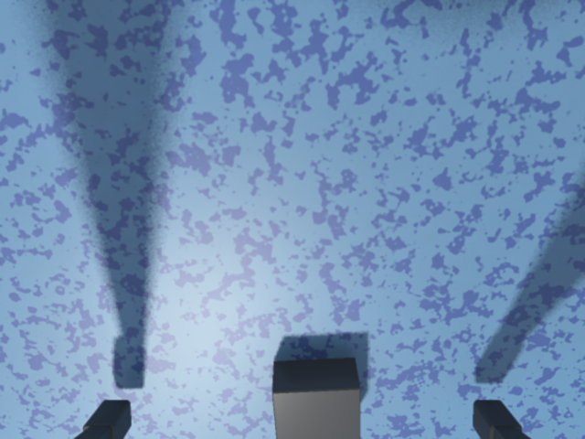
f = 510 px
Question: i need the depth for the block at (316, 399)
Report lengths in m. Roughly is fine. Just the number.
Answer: 0.15

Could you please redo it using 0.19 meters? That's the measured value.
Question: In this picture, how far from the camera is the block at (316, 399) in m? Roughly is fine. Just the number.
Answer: 0.19

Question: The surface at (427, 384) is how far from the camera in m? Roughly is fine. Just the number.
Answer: 0.21

